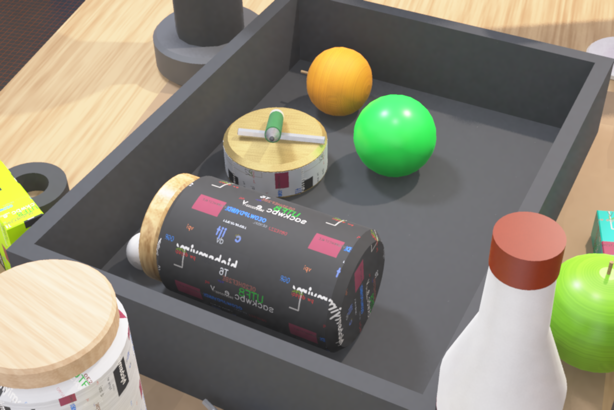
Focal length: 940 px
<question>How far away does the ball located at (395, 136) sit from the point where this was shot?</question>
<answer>Roughly 733 mm.</answer>
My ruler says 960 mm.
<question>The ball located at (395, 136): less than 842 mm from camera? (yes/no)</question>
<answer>No</answer>
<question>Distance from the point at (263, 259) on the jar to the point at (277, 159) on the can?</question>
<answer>206 mm</answer>
